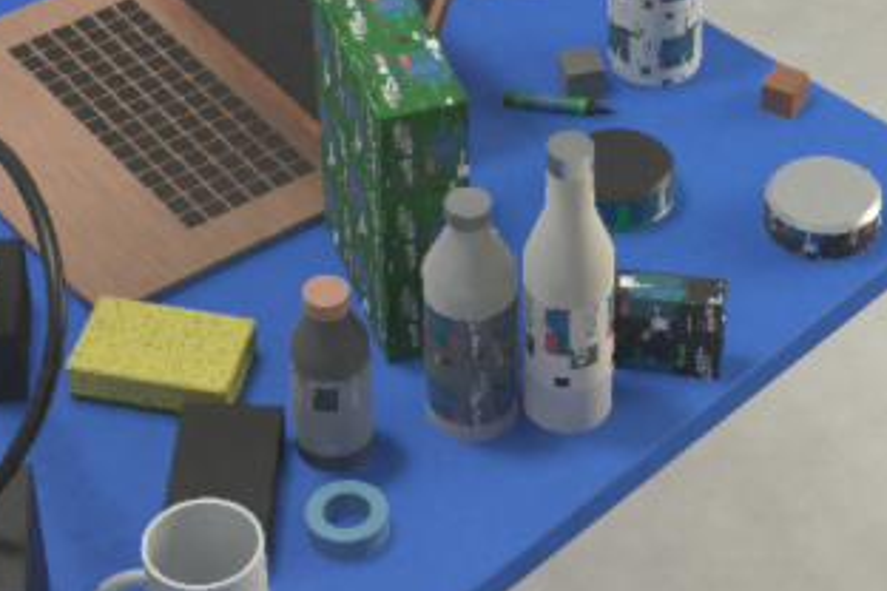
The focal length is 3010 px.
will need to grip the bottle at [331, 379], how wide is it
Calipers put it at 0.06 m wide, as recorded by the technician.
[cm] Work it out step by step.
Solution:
Physical size: about 6.0 cm (given)
No estimate is needed, so the answer is 6.0 cm.
